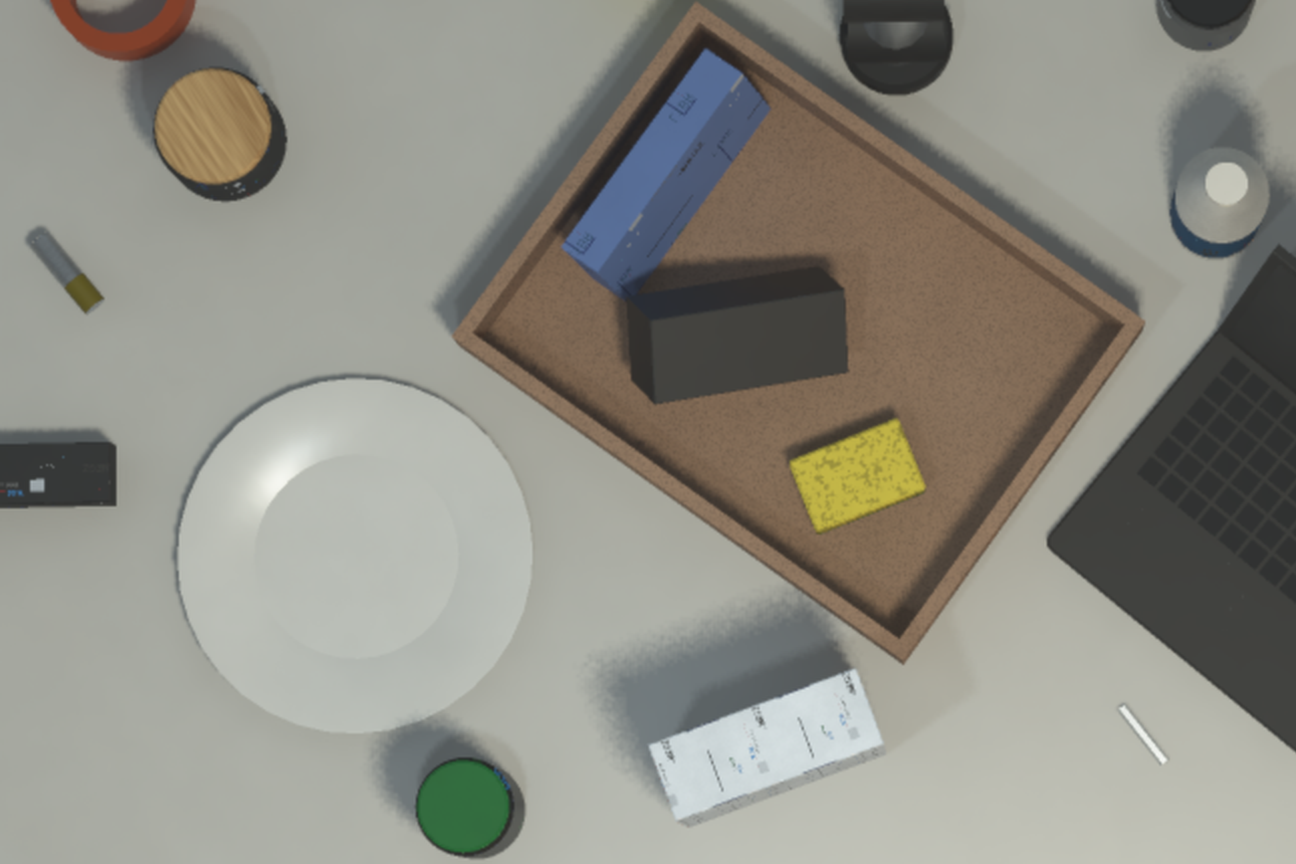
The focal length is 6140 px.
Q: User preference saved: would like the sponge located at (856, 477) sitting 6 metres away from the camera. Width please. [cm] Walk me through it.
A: Depth ~ 444.5 cm
Endpoints: (843, 441), (871, 512)
Span in pixels = sqrt((871 - 843)**2 + (512 - 441)**2) = 76 px
True span = depth * span in pixels / focal length = 444.5 * 76 / 6140 = 5.5 cm
